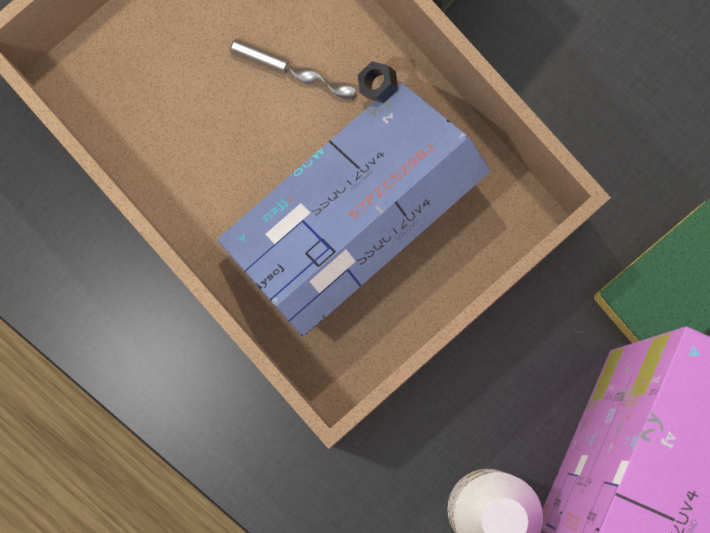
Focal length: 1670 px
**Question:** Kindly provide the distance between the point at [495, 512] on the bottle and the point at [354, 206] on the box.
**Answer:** I get 24.6 centimetres.

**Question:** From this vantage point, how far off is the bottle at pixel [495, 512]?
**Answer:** That's 108.6 centimetres.

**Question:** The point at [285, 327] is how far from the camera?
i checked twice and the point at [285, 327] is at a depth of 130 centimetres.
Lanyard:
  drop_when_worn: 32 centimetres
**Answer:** No need to estimate: it's 130 centimetres.

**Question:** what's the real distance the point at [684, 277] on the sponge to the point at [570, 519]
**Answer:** 24.2 centimetres

